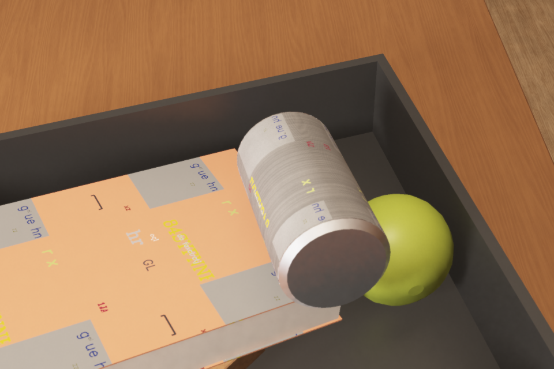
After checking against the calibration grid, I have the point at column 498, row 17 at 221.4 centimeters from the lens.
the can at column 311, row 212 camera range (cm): 45.4
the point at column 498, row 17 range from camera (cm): 221.4
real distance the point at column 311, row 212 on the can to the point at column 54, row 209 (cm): 18.5
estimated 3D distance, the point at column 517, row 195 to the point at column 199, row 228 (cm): 24.7
